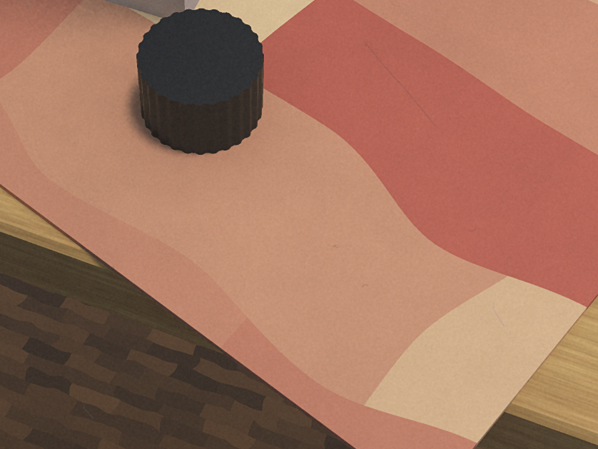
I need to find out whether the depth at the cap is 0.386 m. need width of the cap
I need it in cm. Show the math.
Distance ≈ 40.9 cm
Opposite edges: (139, 86), (263, 76)
Size in pixels = √((263 - 139)² + (86 - 76)²) = 124 px
Focal length ≈ 1460 px
Real size = distance · size in pixels / focal length = 40.9 · 124 / 1460 = 3.5 cm
